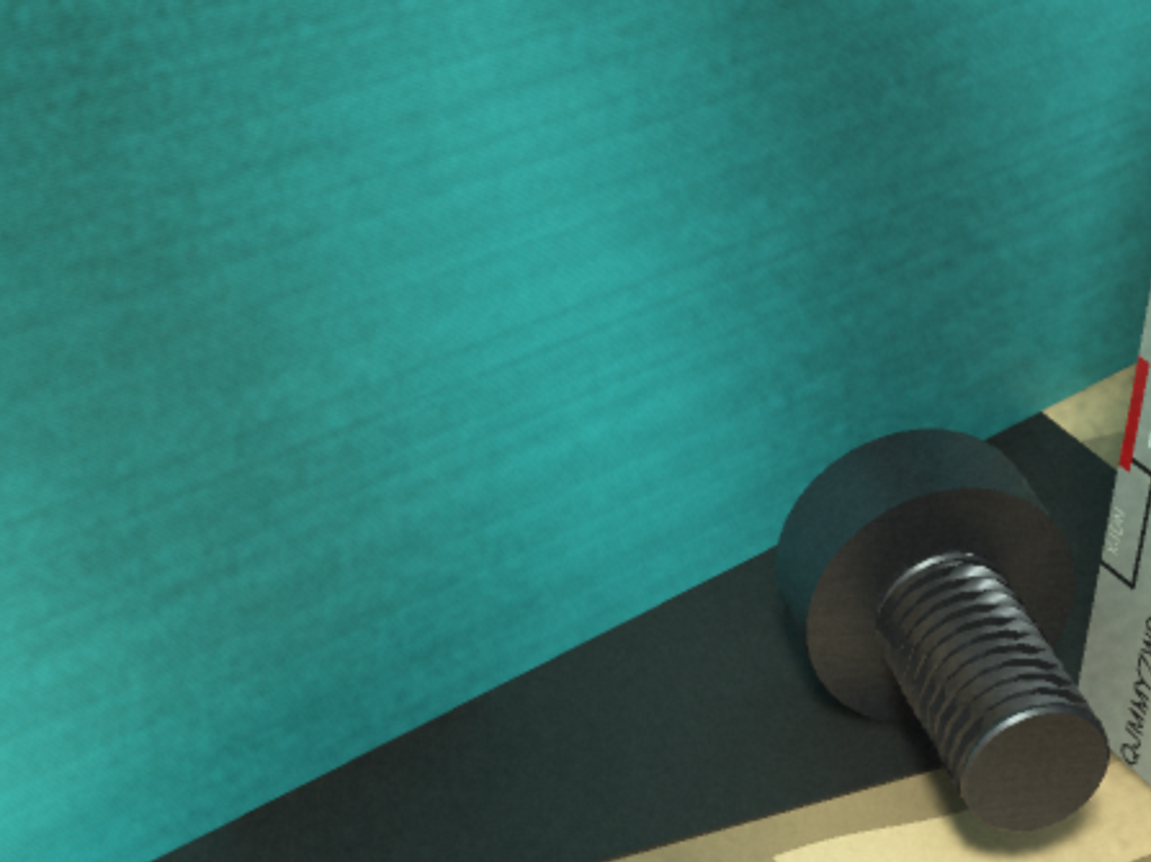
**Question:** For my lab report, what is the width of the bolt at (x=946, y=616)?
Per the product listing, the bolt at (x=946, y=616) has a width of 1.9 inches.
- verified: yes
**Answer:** 1.9 inches

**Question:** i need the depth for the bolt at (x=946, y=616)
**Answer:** Approximately 16.3 inches

